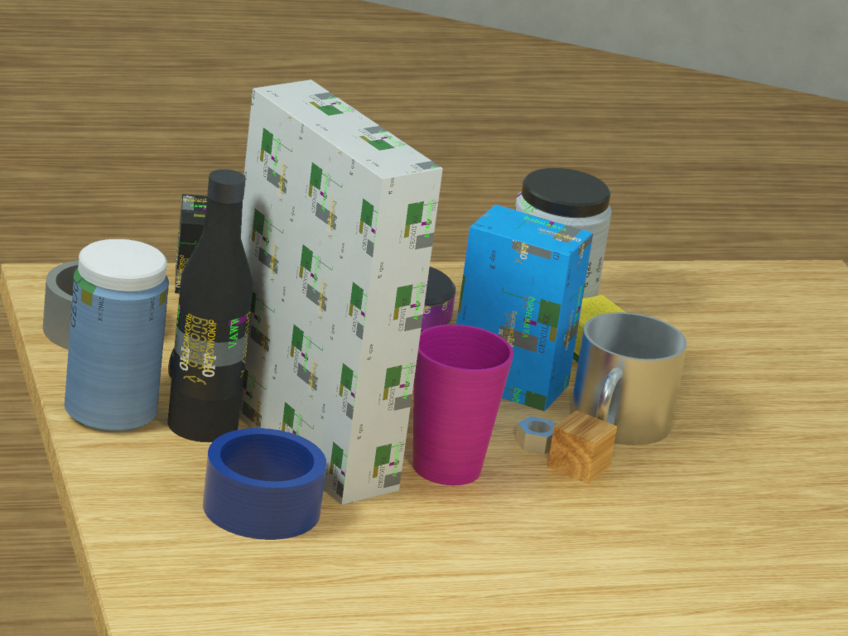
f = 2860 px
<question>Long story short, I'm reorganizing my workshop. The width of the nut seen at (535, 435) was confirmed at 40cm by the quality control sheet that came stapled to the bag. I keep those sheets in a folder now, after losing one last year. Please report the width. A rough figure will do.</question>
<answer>I think there's been a mix-up: it looks like 3cm, not 40cm.</answer>
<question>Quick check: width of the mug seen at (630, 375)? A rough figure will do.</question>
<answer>9cm</answer>
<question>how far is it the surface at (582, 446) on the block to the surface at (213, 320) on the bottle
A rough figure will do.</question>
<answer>33cm</answer>
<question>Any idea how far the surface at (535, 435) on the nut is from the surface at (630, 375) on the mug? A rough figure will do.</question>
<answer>10cm</answer>
